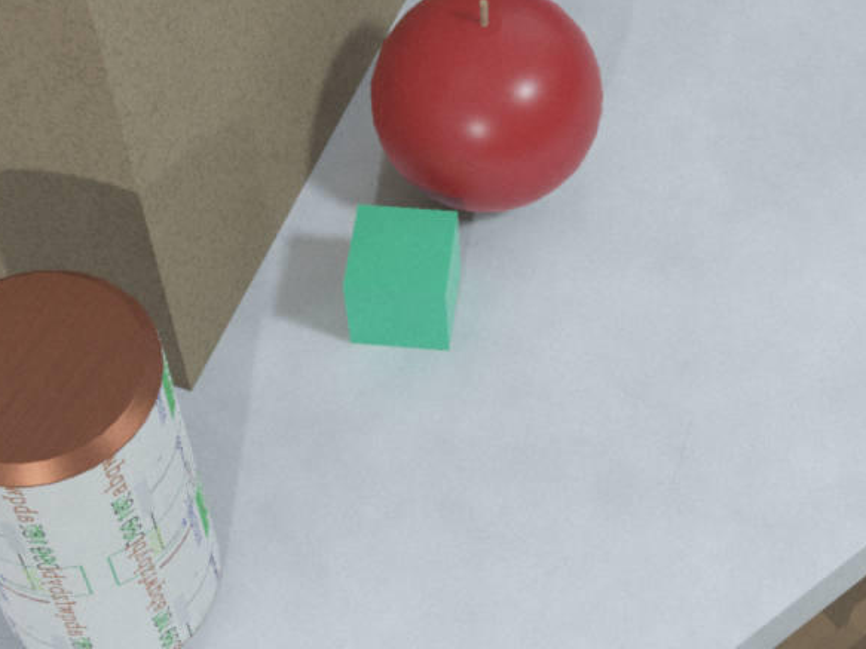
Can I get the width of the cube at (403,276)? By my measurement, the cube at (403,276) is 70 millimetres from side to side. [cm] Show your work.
Real size = 7.0 cm (as stated)
No estimate is needed, so the answer is 7.0 cm.
